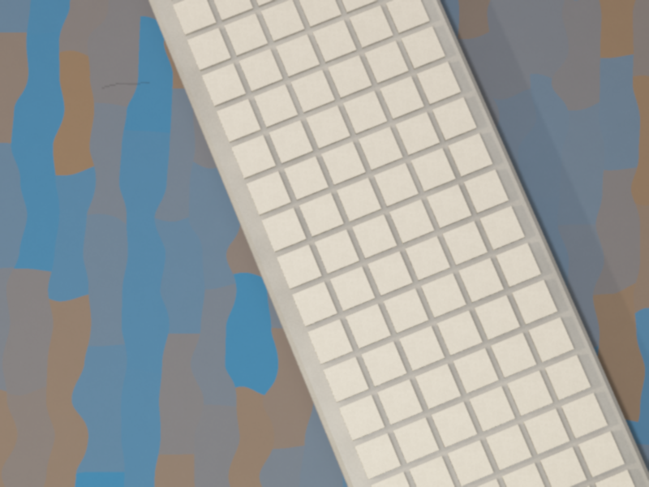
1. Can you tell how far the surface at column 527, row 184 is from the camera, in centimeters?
83.7
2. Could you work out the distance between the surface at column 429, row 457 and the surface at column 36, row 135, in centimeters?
24.3
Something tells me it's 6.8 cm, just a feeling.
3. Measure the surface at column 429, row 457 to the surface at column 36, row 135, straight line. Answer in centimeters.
24.3
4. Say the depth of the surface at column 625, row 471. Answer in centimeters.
79.5
